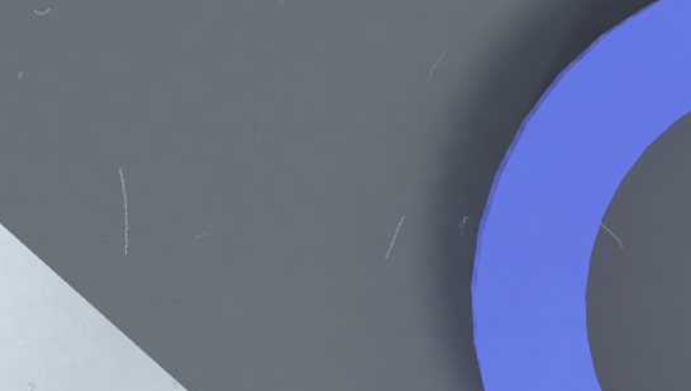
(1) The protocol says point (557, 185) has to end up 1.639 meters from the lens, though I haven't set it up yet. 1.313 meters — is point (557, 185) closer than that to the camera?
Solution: Yep
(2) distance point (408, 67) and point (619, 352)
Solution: Approx. 0.059 meters
